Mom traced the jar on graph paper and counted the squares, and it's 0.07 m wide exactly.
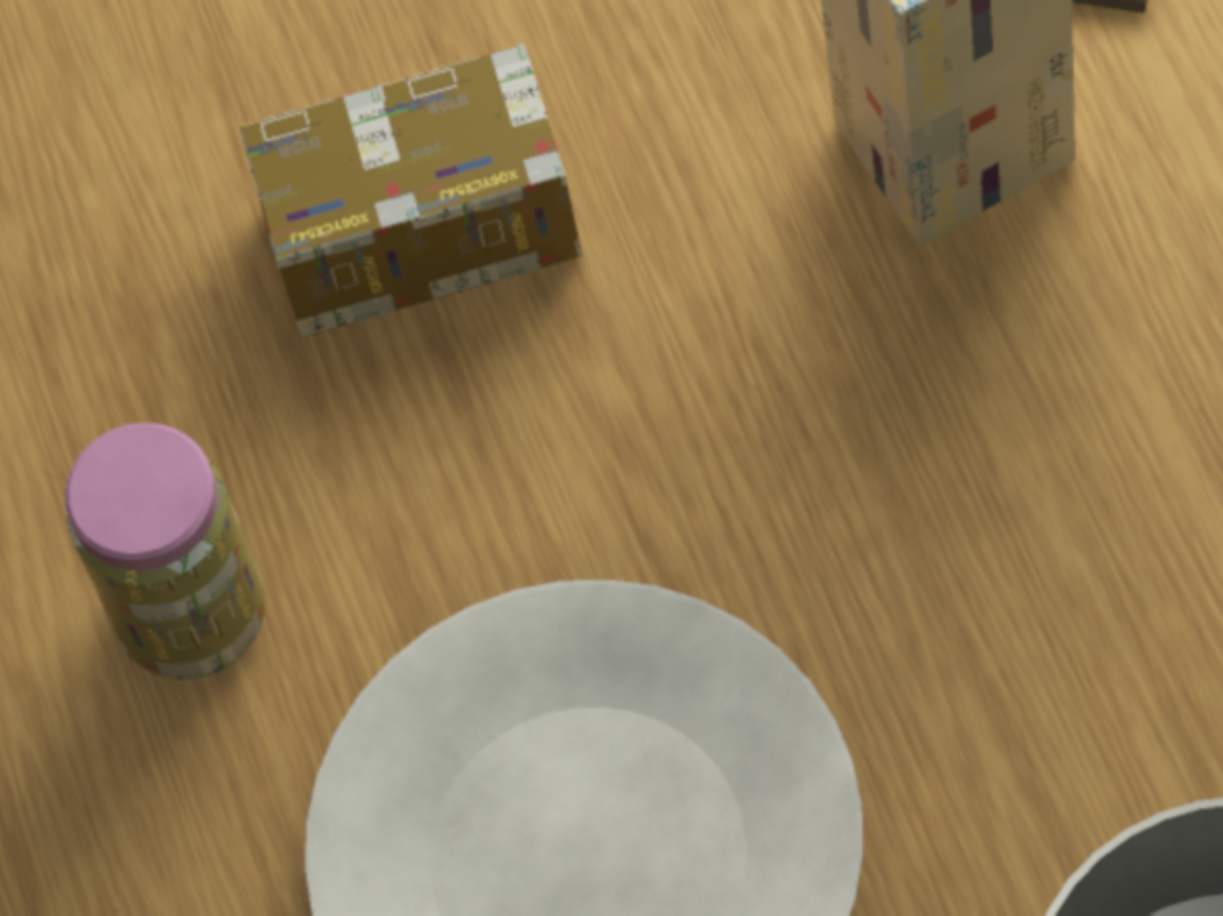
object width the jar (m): 0.07
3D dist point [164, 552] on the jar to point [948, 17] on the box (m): 0.42
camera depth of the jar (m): 2.2
